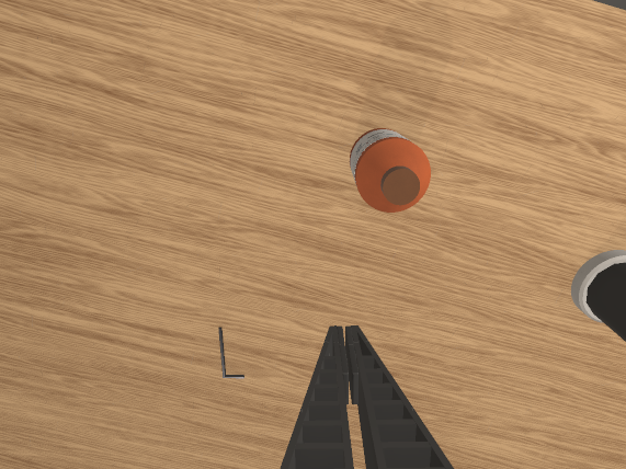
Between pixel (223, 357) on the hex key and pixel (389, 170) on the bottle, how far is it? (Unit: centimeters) 35.2
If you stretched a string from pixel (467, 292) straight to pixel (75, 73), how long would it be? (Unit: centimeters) 50.8
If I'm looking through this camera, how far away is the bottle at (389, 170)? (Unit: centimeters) 34.8
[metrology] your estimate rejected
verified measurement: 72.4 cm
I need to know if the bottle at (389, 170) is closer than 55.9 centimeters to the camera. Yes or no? no
